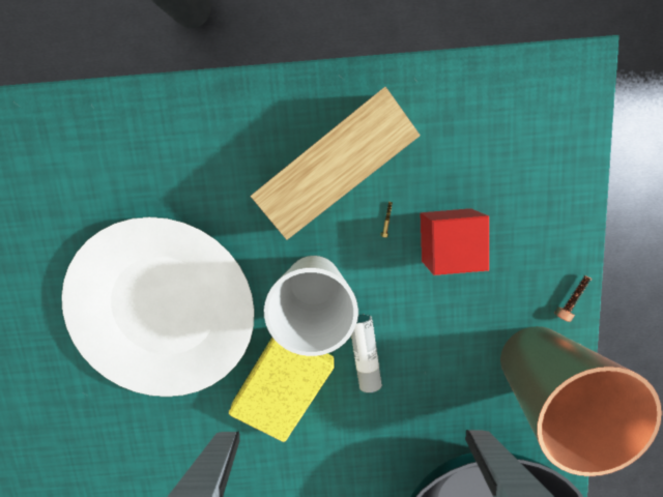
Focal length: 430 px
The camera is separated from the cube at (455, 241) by 342 millimetres.
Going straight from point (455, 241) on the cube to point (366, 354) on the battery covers 131 millimetres.
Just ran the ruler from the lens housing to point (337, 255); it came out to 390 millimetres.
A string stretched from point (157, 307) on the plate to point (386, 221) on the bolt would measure 223 millimetres.
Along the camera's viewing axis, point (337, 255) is 390 millimetres out.
